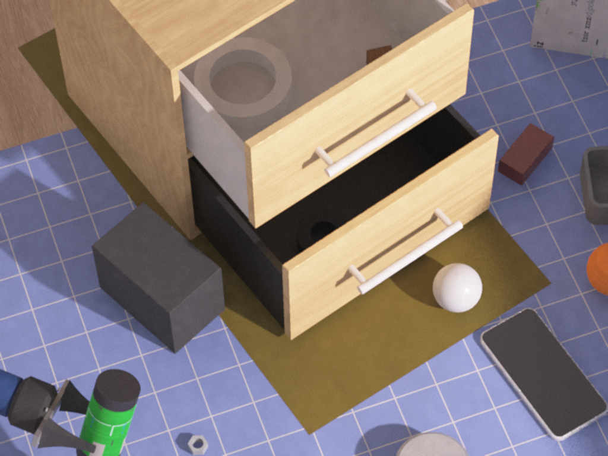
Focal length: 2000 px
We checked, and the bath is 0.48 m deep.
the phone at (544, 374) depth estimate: 2.3 m
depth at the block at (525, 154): 2.4 m
